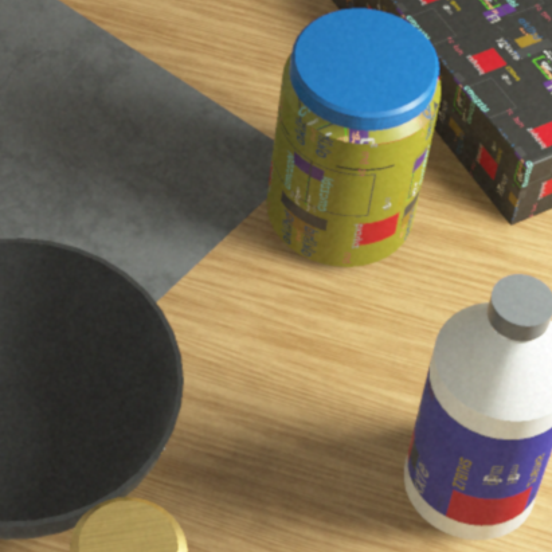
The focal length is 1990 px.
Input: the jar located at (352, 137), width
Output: around 84 mm
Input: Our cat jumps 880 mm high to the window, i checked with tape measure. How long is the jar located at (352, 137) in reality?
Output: around 153 mm
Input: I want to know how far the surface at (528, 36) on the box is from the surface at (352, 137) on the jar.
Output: around 193 mm
